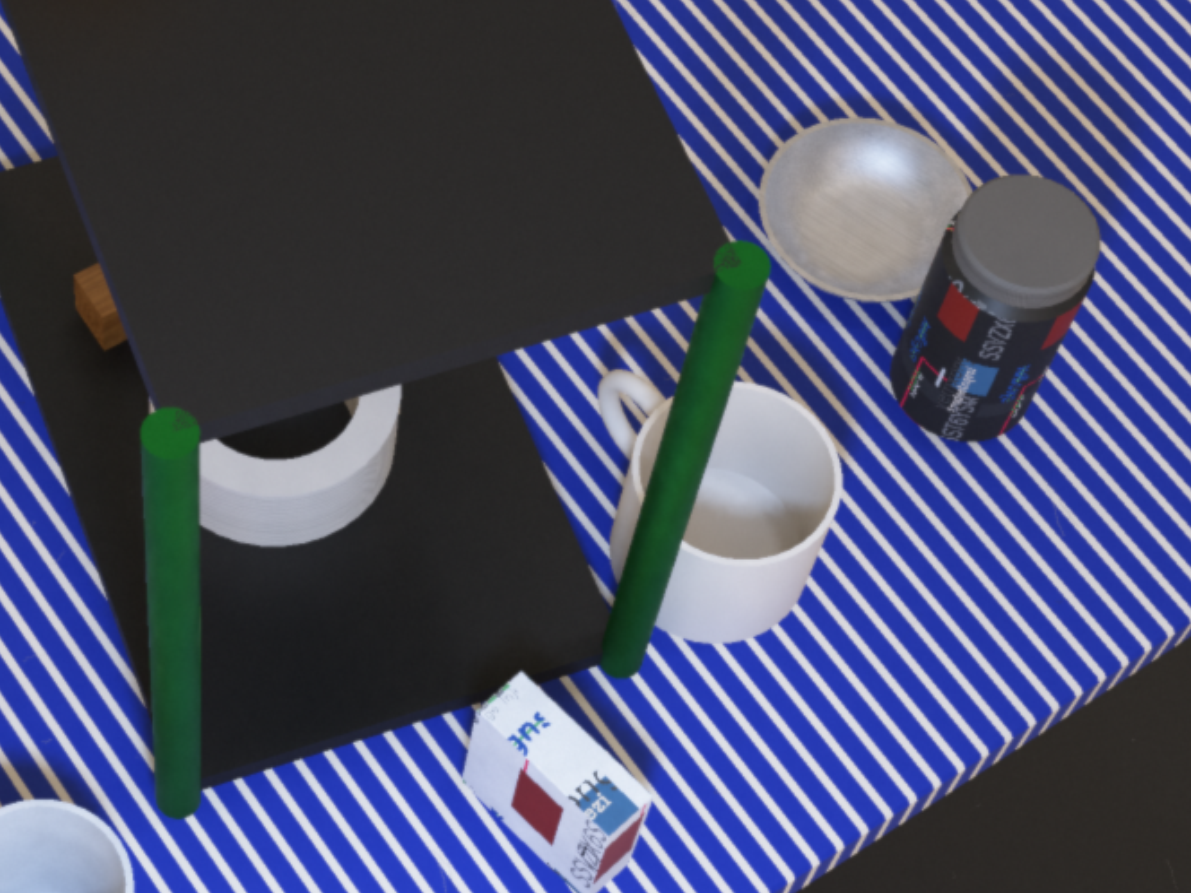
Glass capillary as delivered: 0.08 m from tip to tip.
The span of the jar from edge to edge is 0.06 m.
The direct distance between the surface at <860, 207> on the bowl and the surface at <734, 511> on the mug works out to 0.18 m.
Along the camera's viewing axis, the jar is 1.24 m out.
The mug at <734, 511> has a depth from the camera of 1.32 m.
